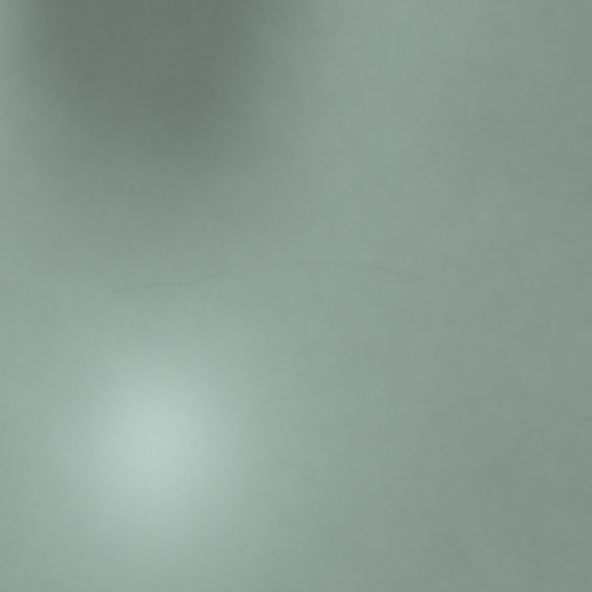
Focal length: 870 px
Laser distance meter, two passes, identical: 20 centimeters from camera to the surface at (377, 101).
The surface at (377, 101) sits 20 centimeters from the camera.
